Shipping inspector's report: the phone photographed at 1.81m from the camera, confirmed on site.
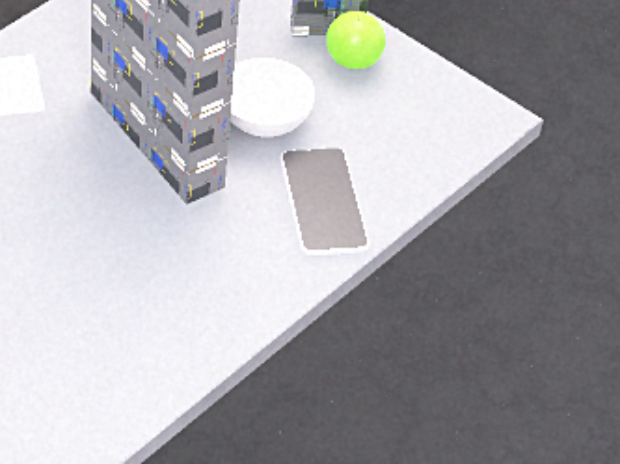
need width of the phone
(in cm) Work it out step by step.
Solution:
Depth ≈ 181.0 cm (from the question)
Edge pixels: (293, 209), (357, 194)
Size in pixels = sqrt((357 - 293)^2 + (209 - 194)^2) = 66 px
Focal length ≈ 1890 px
Actual size = depth * size in pixels / focal length = 181.0 * 66 / 1890 = 6.3 cm
